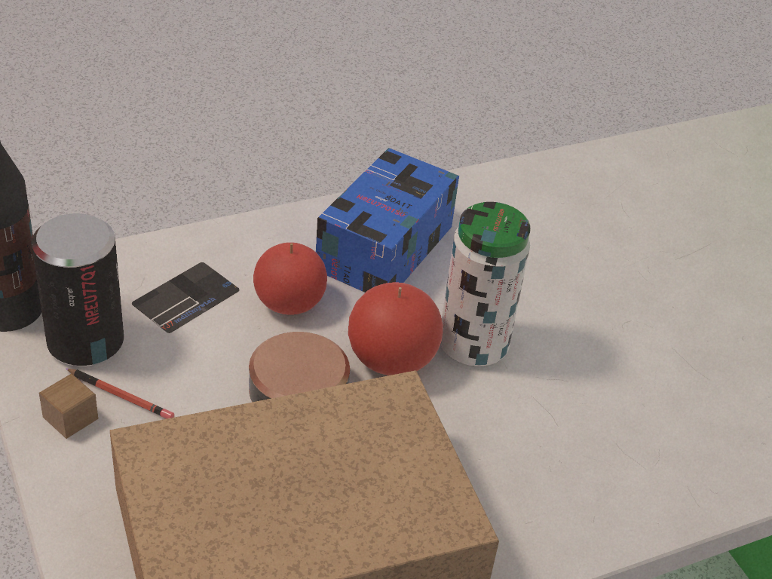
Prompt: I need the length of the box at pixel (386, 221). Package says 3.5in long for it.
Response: 3.5in

